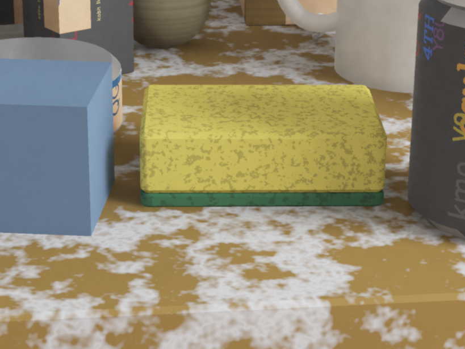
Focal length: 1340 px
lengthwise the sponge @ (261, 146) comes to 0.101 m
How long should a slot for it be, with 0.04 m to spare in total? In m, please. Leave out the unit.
0.141
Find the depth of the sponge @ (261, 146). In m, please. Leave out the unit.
0.547
